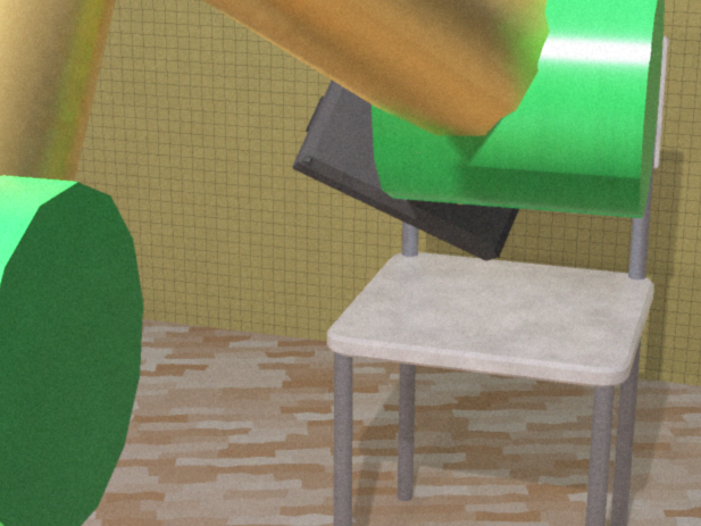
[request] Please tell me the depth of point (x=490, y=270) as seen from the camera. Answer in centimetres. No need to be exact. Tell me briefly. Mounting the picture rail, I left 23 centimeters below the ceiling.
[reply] Looks like 238 centimeters.
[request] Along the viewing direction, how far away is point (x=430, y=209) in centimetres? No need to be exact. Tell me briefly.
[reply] Estimated at 64 centimeters.
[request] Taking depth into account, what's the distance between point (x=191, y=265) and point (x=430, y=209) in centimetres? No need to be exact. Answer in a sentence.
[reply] They're about 274 centimeters apart.
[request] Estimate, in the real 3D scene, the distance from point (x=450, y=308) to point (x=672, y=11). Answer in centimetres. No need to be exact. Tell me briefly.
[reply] Roughly 98 centimeters.
